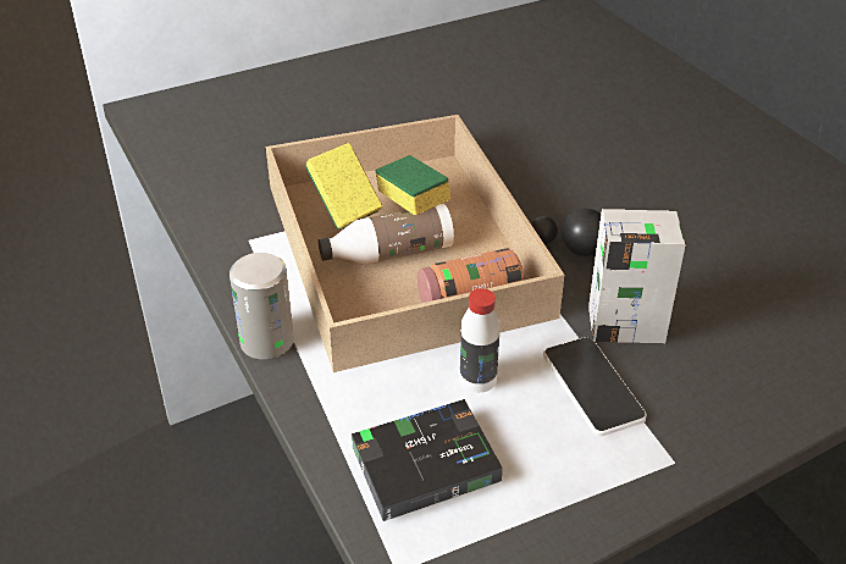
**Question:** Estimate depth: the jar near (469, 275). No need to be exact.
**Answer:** It's about 124cm away.

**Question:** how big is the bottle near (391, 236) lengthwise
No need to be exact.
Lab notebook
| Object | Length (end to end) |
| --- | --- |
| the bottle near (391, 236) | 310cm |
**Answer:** Roughly 18cm. The 310cm figure must have the wrong number or unit.

